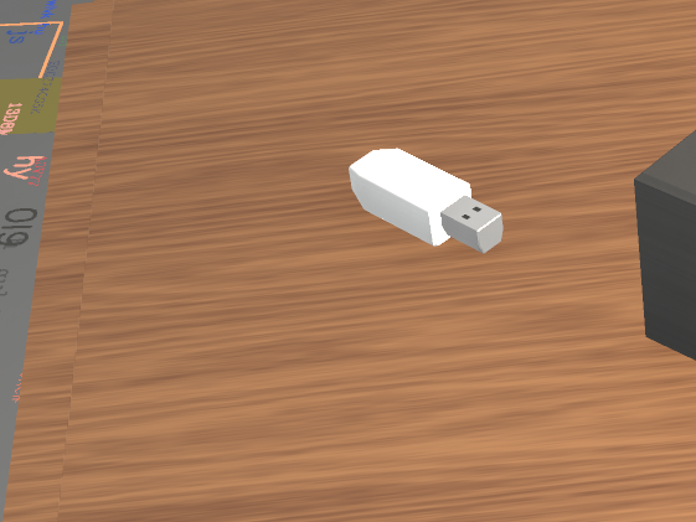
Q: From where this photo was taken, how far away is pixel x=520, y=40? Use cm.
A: Maybe 61.4 cm.
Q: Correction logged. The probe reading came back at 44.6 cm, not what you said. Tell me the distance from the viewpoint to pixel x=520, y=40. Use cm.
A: The depth is 44.6 cm.
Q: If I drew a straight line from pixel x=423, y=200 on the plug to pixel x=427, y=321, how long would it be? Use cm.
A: 2.3 cm
